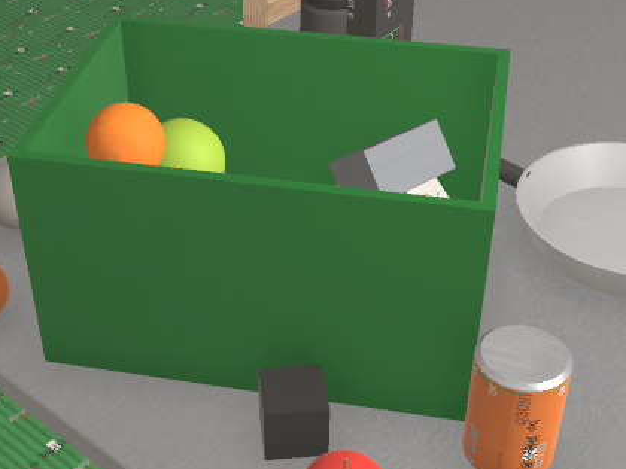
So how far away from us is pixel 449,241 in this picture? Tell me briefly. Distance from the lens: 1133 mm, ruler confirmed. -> Pixel 449,241 is at a depth of 1133 mm.
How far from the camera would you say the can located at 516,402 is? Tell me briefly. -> Relative to the camera, the can located at 516,402 sits at a depth of 1130 mm.
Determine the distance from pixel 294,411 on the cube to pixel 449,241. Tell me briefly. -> From pixel 294,411 on the cube to pixel 449,241 it is 253 mm.
